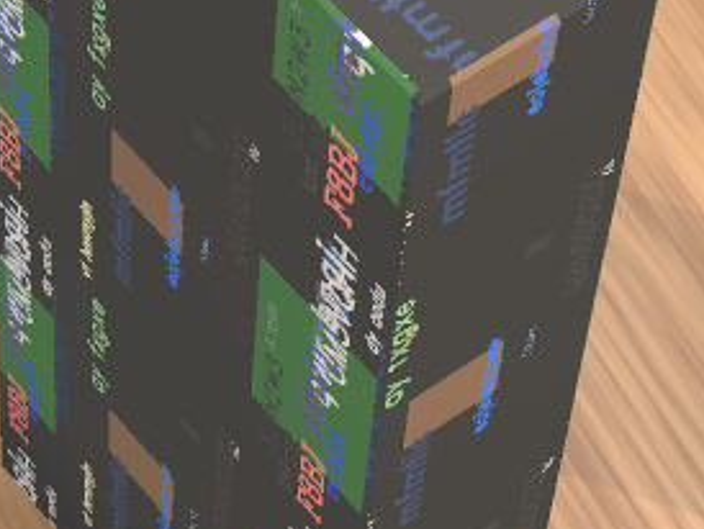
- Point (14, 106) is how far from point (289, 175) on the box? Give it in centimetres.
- 7.4 cm
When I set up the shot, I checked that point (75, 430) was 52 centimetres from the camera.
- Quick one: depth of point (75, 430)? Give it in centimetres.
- 52 cm
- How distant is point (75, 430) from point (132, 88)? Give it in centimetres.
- 9.8 cm
